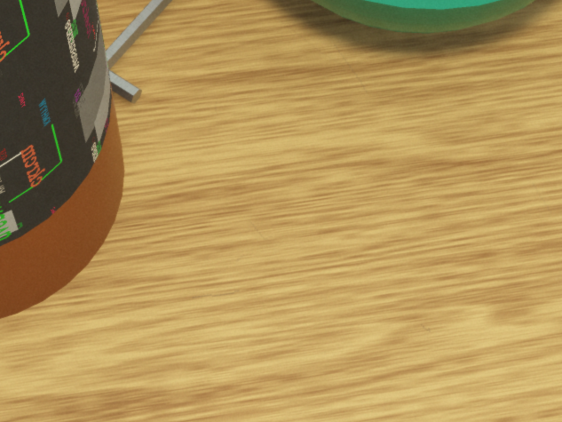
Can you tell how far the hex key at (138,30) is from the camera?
41.8 cm

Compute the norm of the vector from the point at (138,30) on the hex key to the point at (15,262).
9.2 cm

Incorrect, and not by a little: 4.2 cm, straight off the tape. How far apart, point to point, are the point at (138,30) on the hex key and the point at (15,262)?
4.2 cm

